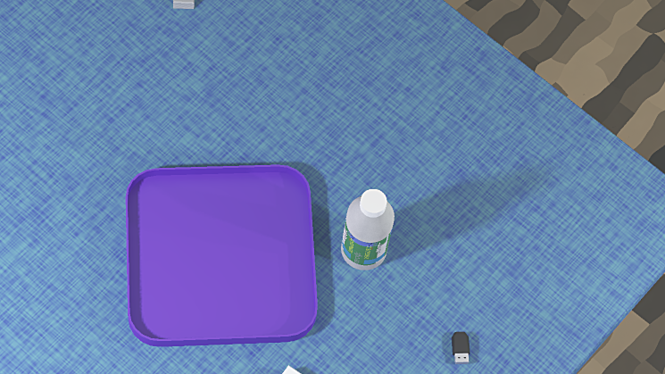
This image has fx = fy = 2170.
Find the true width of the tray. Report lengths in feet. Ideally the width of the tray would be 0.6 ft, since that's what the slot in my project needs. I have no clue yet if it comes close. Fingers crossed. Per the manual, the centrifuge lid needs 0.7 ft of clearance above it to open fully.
I'd estimate 0.7 ft.
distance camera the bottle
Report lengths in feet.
8.2 ft.
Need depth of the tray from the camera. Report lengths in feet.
Maybe 8.5 ft.
